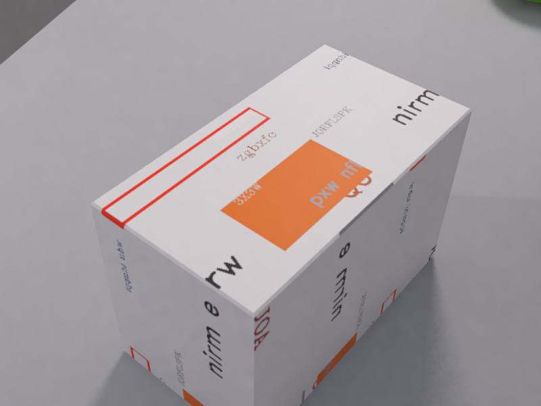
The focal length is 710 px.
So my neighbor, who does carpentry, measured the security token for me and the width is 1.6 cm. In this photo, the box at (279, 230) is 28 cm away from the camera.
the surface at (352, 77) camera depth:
35.7 cm
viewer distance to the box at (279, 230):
28 cm
